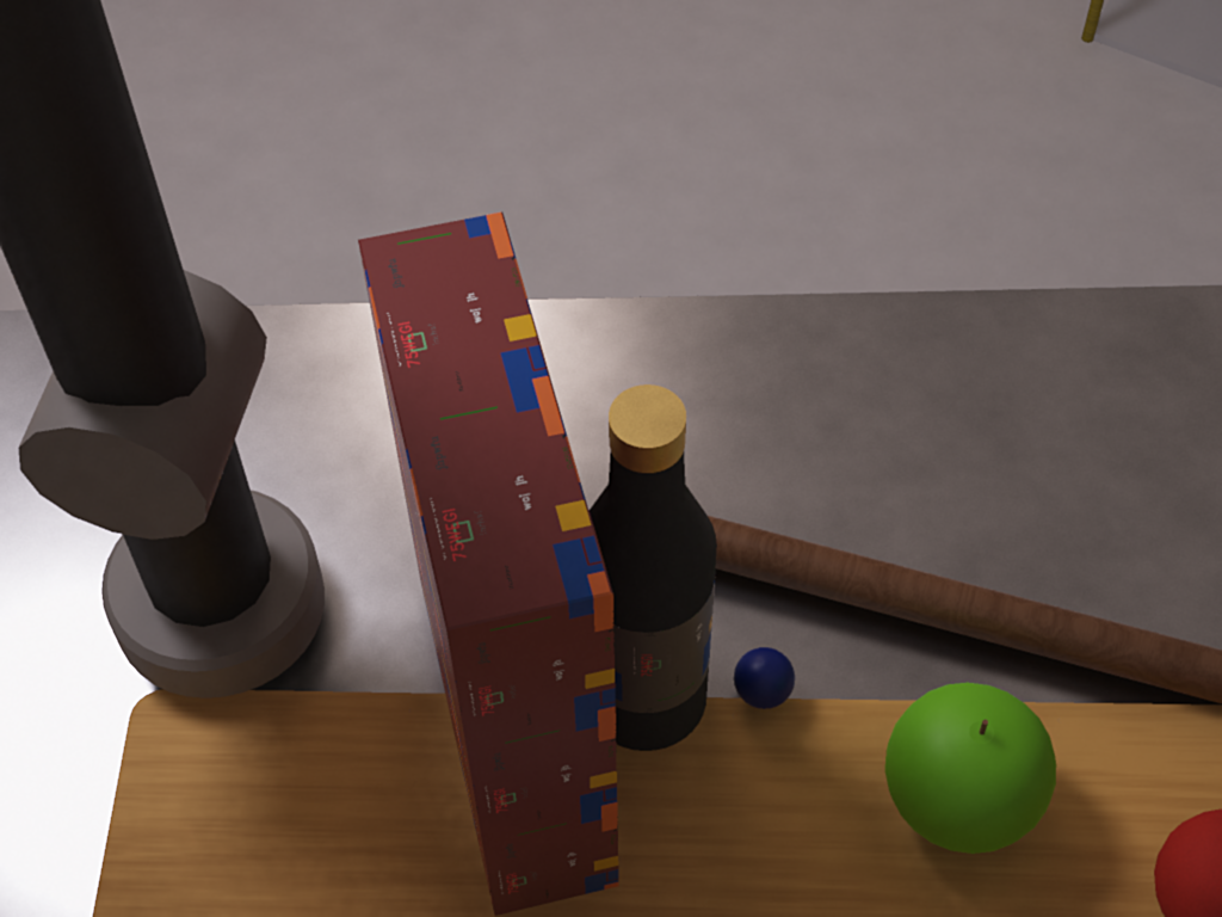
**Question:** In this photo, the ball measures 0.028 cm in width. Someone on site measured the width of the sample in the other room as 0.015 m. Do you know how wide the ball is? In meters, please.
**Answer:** It looks closer to 0.028 m, so I'd double-check that 0.028 cm.

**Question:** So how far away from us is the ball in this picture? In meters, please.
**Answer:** 0.886 m from the camera.

